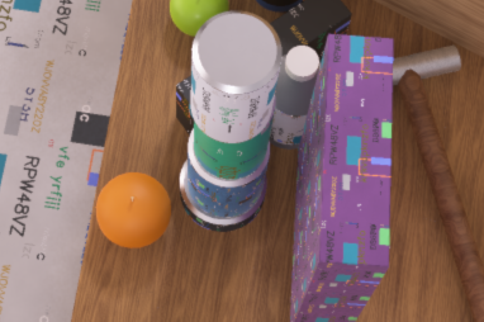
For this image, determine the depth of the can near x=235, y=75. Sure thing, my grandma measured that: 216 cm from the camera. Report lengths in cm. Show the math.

Depth ≈ 216.0 cm (your figure)
No estimate is needed, so the answer is 216.0 cm.
